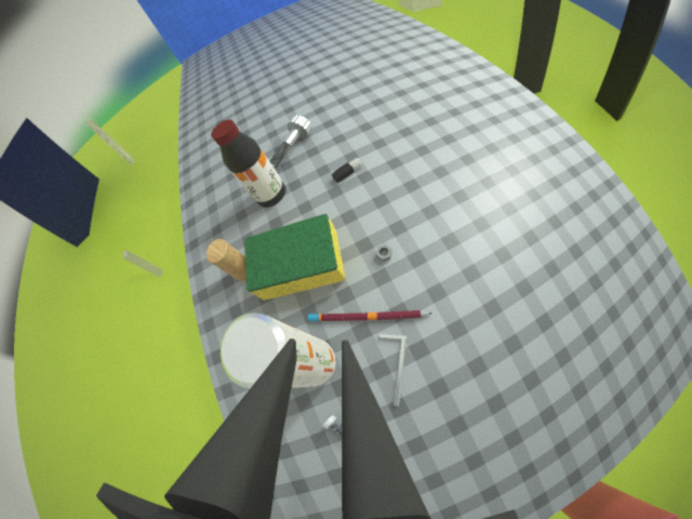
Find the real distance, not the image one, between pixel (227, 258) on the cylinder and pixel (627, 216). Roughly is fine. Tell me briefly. The distance is about 0.52 metres.
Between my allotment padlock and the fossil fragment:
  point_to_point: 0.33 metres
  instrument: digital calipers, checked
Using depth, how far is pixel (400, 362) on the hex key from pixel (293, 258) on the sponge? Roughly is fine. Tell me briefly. 0.15 metres
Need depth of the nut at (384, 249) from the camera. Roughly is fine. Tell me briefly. Estimated at 0.33 metres.
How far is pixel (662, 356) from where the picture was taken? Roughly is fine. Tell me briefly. Around 0.2 metres.
